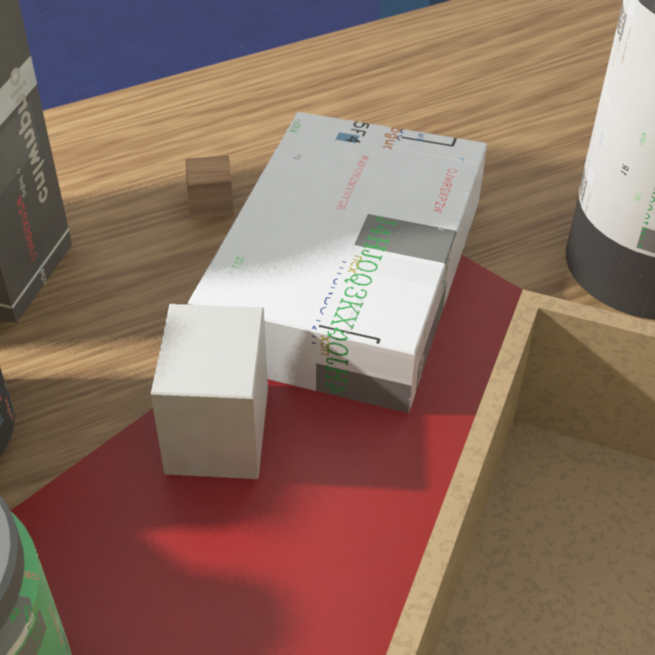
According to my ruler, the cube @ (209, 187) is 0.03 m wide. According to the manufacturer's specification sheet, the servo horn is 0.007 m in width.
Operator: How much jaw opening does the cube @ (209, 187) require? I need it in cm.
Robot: 3
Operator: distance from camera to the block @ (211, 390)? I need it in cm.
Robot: 52.2
